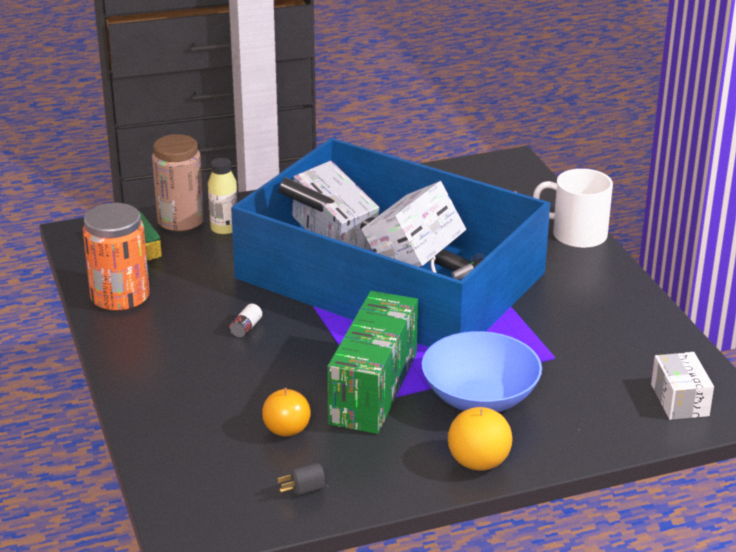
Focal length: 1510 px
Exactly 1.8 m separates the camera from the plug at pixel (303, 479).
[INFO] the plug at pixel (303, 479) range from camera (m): 1.8
